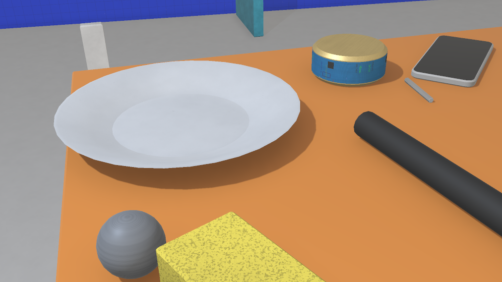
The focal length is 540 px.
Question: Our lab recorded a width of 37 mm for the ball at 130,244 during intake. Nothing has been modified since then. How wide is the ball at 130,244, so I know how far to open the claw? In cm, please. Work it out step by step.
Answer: True span ≈ 3.7 cm, as given
So the width is 3.7 cm.
